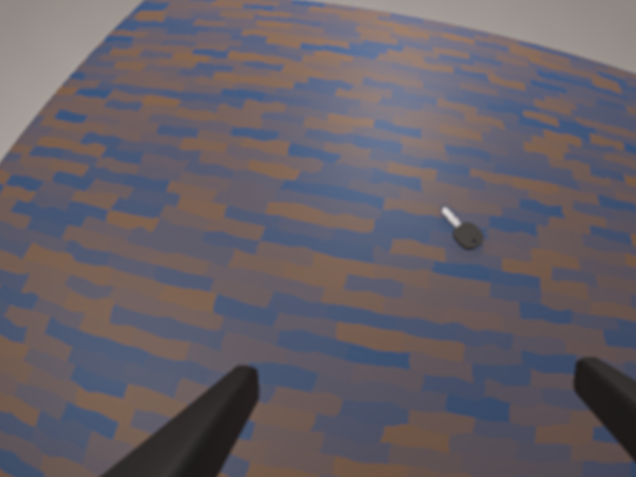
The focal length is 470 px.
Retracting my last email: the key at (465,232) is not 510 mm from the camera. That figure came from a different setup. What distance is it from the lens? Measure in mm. ~402 mm.
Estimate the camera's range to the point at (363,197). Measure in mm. ~426 mm.
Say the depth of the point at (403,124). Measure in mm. ~485 mm.
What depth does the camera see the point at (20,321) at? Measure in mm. ~344 mm.
